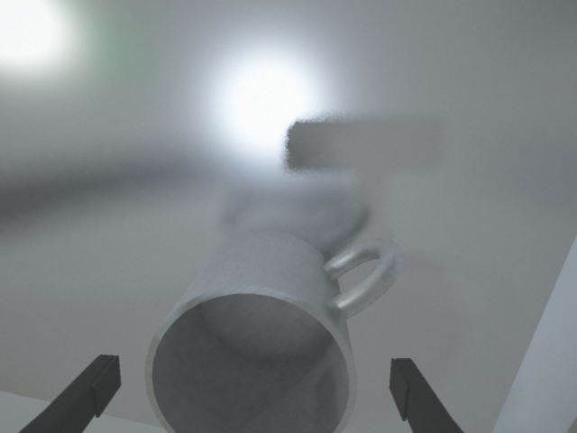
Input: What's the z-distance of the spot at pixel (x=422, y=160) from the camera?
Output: approximately 0.2 metres
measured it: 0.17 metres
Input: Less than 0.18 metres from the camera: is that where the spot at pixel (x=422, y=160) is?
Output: yes
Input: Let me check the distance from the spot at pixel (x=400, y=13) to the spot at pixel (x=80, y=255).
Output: approximately 0.18 metres
